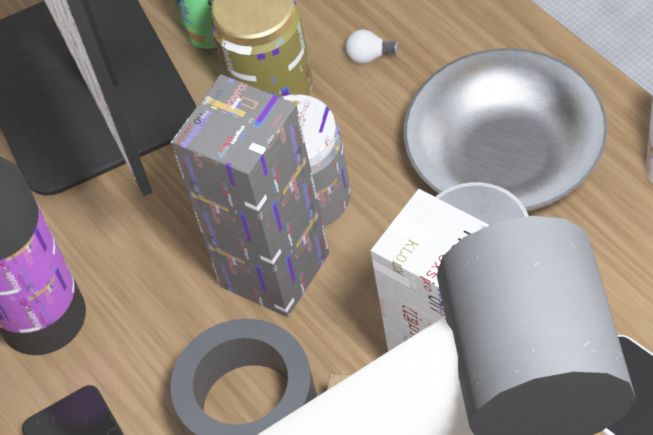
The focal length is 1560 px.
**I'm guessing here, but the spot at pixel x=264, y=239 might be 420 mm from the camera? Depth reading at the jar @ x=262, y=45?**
That's 1338 mm.

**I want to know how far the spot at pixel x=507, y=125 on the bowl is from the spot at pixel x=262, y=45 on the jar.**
I get 229 mm.

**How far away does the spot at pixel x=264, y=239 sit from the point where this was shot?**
Close to 1203 mm.

